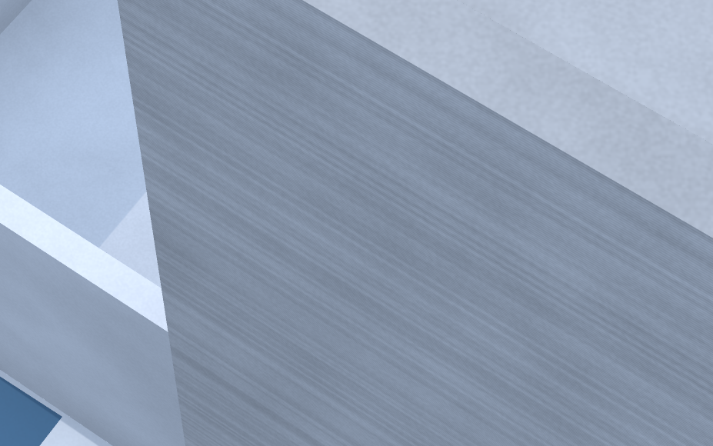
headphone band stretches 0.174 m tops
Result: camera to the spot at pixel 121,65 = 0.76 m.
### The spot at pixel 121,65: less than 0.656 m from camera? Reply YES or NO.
NO.

